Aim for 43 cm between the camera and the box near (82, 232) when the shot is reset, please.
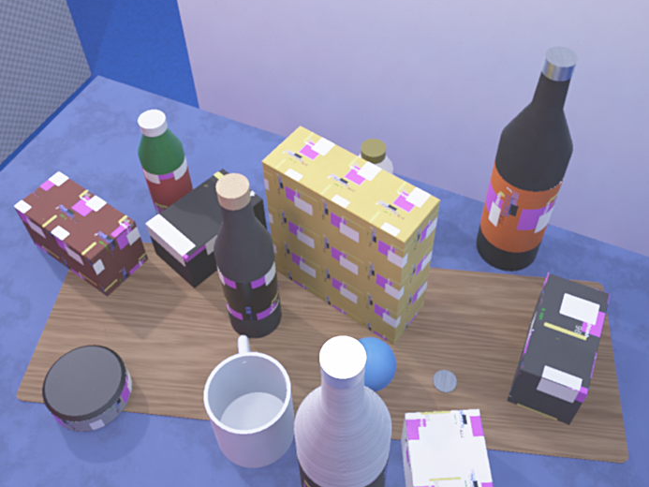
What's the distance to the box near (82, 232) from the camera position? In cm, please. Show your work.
Physical span ≈ 9.1 cm
Edge pixels: (60, 261), (103, 201)
Span in the image = √((103 - 60)² + (261 - 201)²) = 74 px
Focal length ≈ 720 px
Distance from the camera = focal length · physical span / span in the image = 720 · 9.1 / 74 = 88.5 cm
